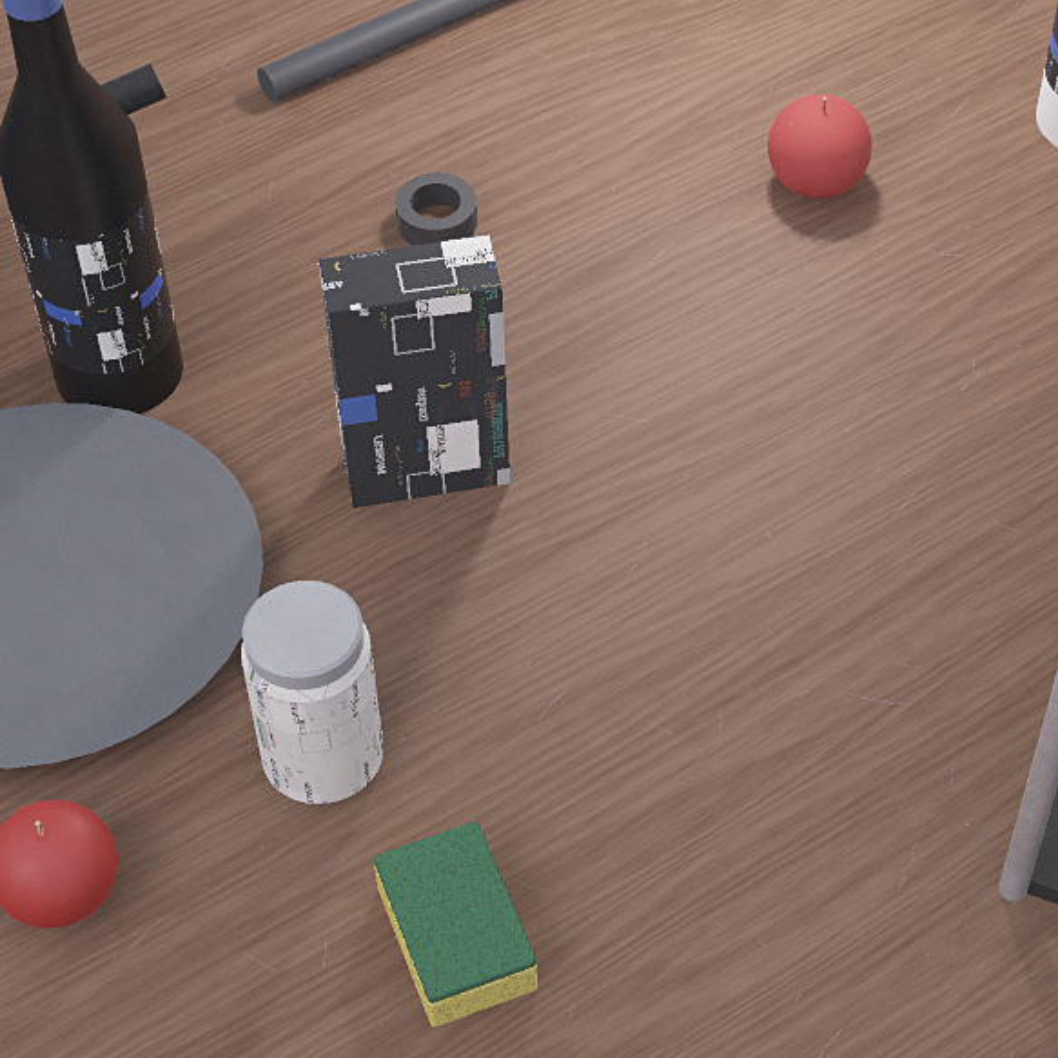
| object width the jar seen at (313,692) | 0.063 metres |
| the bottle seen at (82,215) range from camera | 1.289 metres |
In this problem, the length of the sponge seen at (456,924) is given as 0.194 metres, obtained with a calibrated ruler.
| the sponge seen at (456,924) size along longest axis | 0.194 metres |
